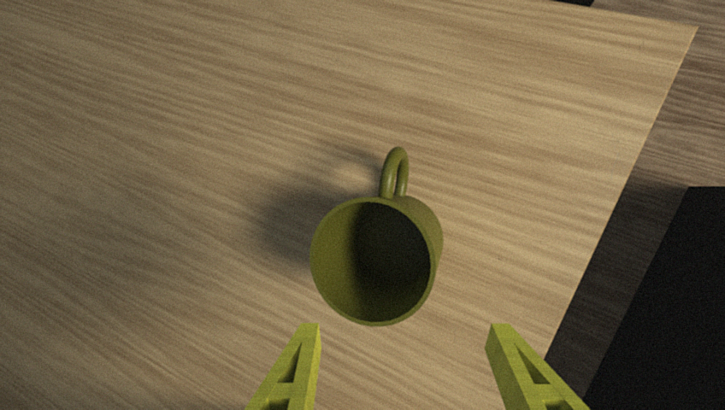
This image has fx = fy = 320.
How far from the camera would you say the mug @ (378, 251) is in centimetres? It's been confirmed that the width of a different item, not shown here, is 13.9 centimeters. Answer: Around 29.2 centimeters.
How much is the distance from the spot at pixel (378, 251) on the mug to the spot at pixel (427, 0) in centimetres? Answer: Around 22.3 centimeters.
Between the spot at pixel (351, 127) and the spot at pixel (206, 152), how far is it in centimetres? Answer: Around 16.9 centimeters.
